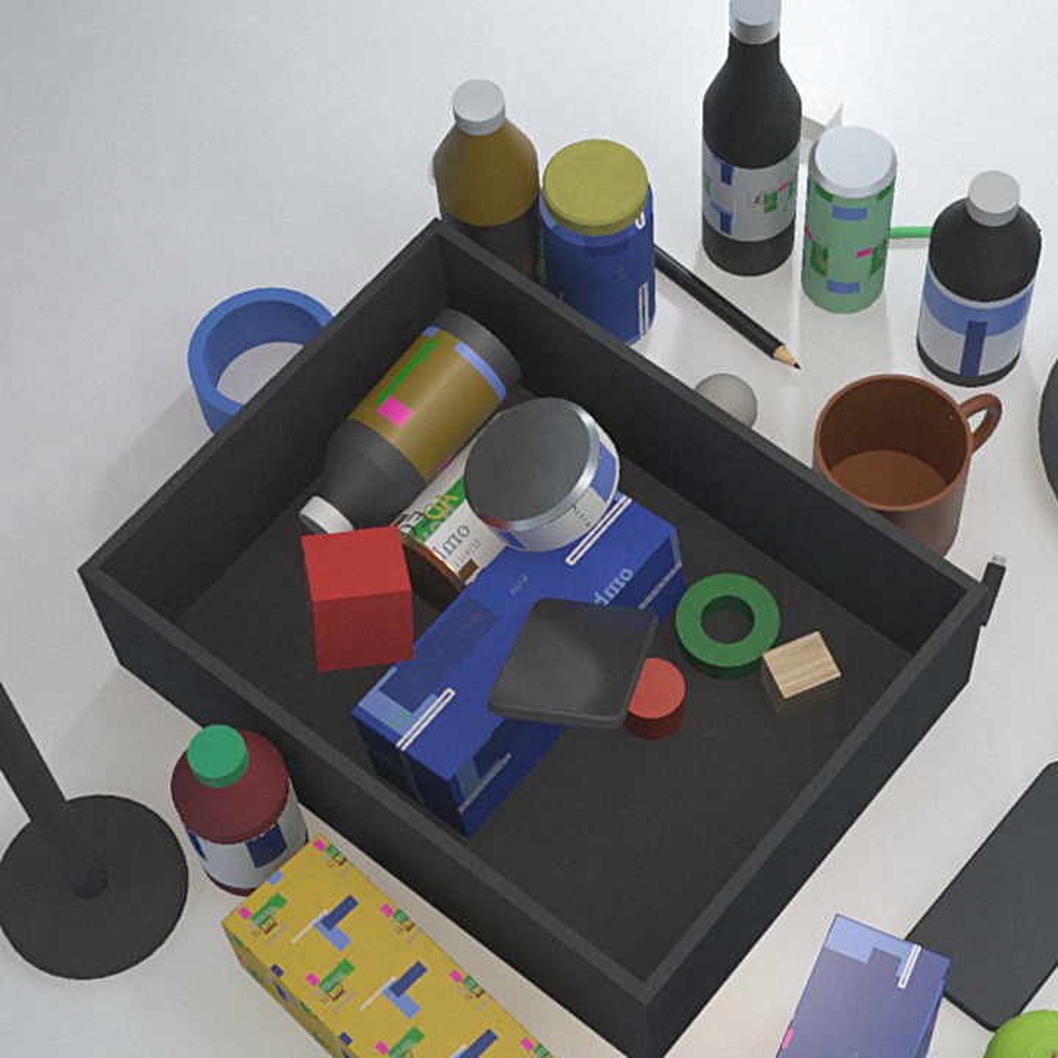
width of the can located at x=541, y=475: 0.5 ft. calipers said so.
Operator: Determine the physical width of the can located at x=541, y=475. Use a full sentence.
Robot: The can located at x=541, y=475 has a width of 0.5 ft.
